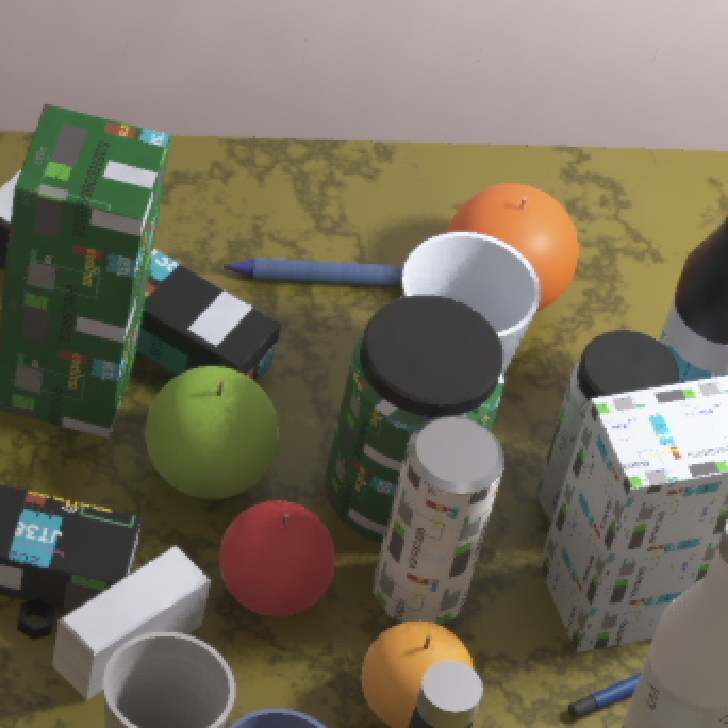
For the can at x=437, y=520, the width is 0.05 m.
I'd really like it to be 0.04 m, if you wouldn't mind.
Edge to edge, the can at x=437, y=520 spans 0.05 m.
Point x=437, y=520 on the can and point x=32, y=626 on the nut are 0.23 m apart.
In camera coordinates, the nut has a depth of 2.15 m.
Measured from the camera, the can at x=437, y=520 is 2.11 m away.
